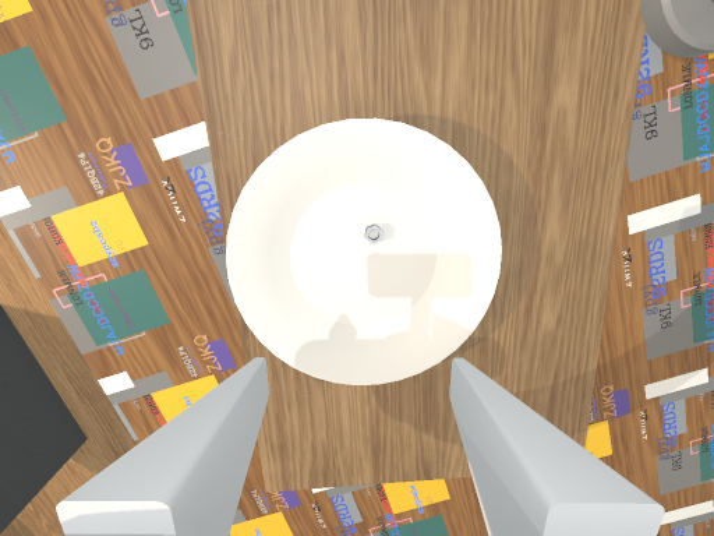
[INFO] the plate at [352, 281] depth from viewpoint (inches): 11.7
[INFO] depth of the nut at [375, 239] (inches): 11.1
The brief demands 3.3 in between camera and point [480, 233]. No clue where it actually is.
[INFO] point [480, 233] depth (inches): 10.8
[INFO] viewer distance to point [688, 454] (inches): 14.4
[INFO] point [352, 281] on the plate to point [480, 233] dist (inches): 4.1
